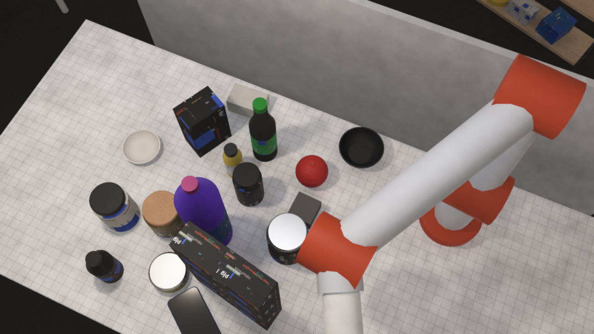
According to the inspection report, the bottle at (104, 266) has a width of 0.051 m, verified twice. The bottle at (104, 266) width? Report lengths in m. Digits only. 0.051
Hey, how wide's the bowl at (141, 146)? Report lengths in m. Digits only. 0.088
